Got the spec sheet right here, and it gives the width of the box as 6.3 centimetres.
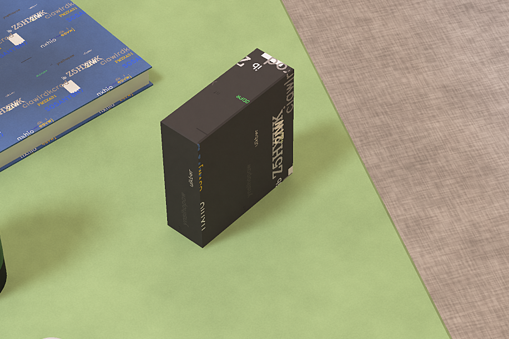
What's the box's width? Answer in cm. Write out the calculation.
True size = 6.3 cm, as given
No estimate is needed, so the answer is 6.3 cm.
